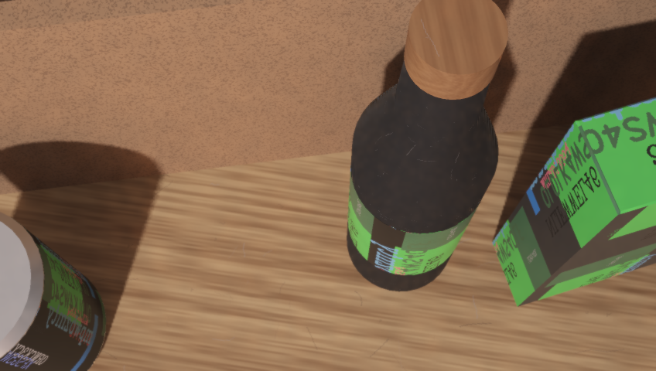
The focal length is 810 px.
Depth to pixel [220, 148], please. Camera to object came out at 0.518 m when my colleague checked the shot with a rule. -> 0.518 m
